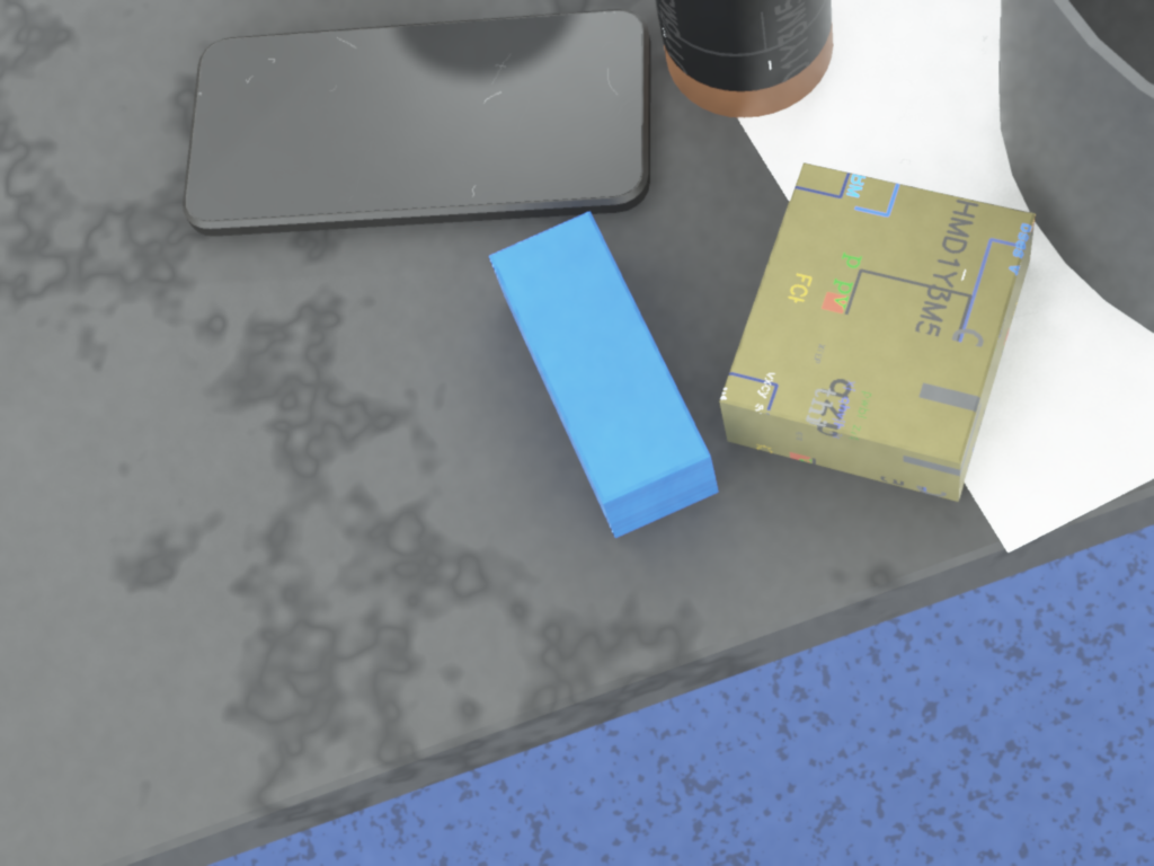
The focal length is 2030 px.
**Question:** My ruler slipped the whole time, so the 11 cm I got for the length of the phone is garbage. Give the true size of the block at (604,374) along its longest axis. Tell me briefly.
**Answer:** Maybe 9.1 cm.

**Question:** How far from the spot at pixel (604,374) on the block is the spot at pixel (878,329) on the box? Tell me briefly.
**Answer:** ~7.8 cm

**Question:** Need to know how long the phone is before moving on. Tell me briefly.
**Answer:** Around 14.9 cm, longest side.

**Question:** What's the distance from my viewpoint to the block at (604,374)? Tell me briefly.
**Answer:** About 57.3 cm from the camera.

